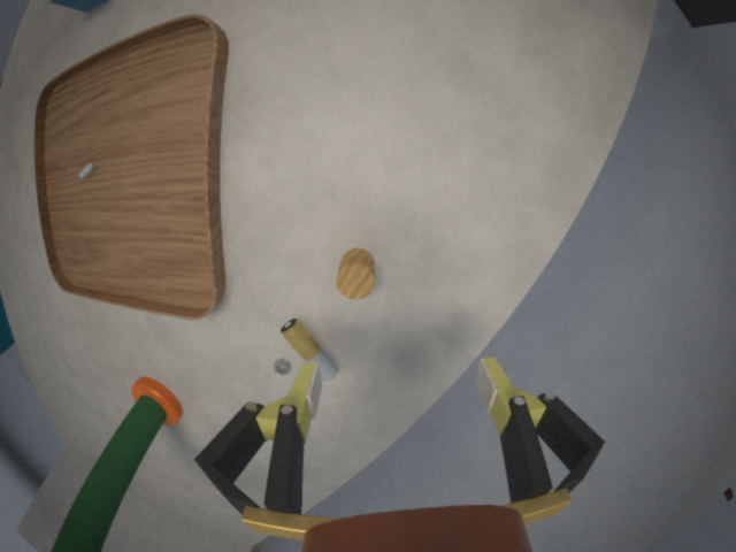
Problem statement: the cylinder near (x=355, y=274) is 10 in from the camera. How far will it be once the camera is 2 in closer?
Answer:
8 in.
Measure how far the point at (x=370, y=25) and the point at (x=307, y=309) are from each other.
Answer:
12.4 in.
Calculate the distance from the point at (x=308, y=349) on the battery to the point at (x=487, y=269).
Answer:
8.7 in.
